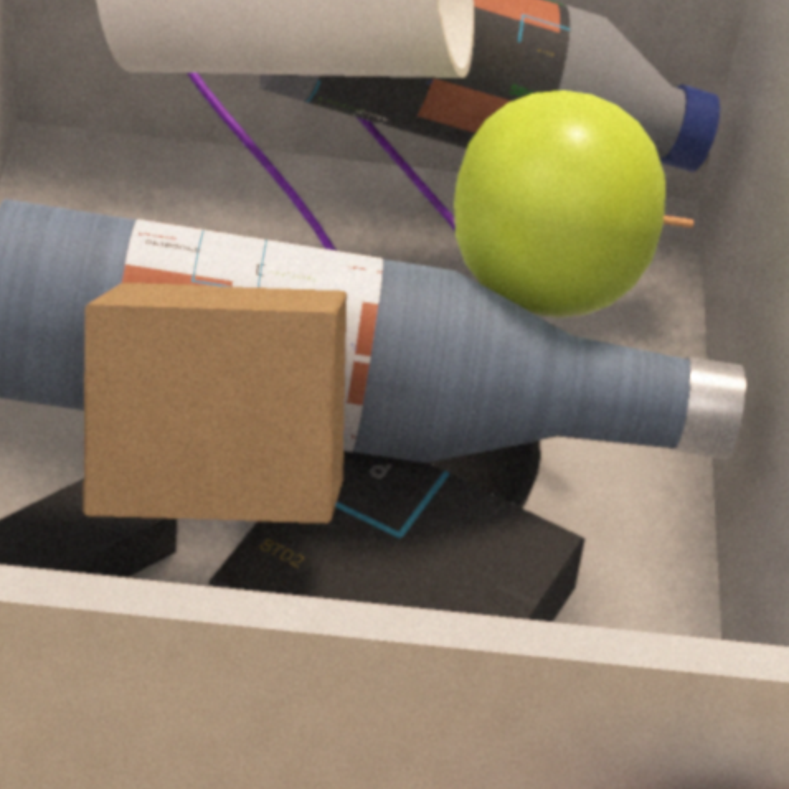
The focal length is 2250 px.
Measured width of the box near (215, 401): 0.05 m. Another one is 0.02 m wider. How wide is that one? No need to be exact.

0.07 m.

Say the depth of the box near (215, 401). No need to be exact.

About 0.44 m.

